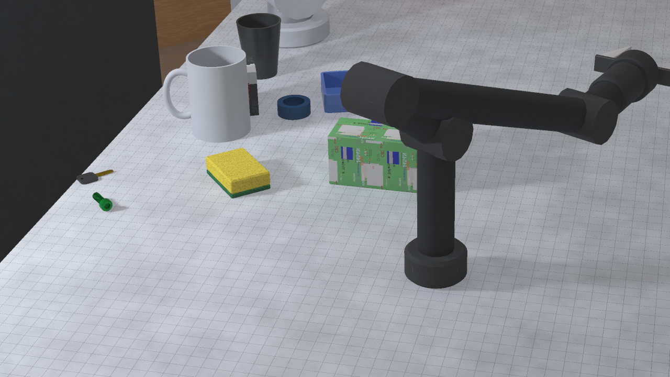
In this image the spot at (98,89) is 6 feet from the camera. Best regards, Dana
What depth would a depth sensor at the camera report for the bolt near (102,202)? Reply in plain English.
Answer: 4 feet.
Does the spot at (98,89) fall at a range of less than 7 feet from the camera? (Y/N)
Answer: Y.
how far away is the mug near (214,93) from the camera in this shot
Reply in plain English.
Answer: The depth is 4.3 feet.
